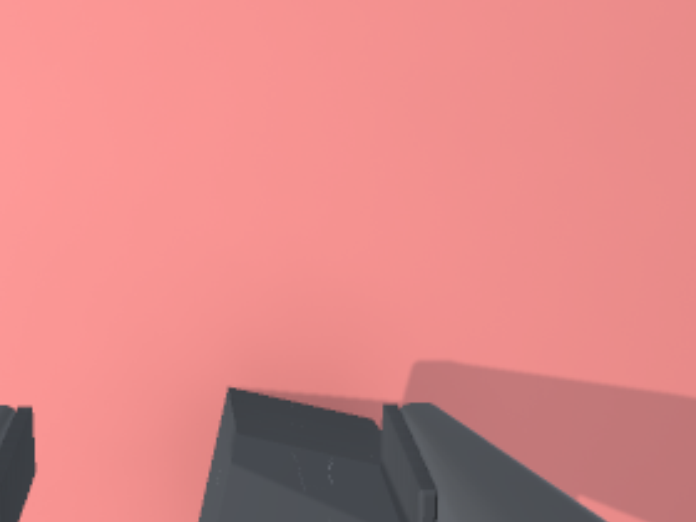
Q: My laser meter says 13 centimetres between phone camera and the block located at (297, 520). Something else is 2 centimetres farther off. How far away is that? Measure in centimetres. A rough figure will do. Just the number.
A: 15
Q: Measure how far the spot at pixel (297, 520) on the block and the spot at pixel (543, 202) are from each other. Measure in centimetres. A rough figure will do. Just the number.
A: 7
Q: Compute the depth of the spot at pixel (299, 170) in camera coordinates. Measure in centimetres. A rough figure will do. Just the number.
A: 15
